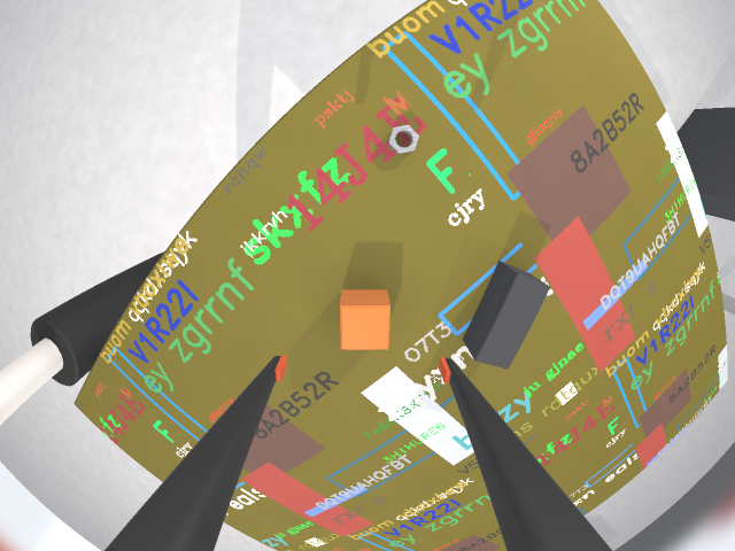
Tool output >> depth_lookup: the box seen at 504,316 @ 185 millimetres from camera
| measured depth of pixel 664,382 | 250 millimetres. |
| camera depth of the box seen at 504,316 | 185 millimetres. |
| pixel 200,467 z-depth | 59 millimetres. |
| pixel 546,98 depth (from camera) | 175 millimetres. |
